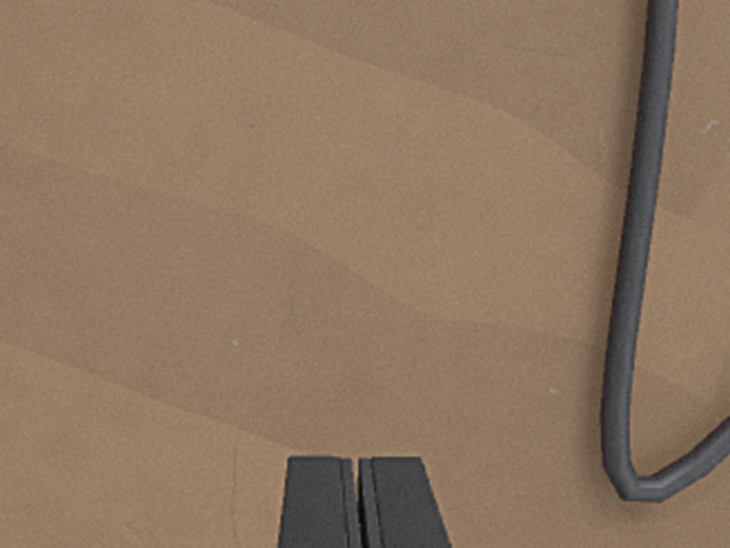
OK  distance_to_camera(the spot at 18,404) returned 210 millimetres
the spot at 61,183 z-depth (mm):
208
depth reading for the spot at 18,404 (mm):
210
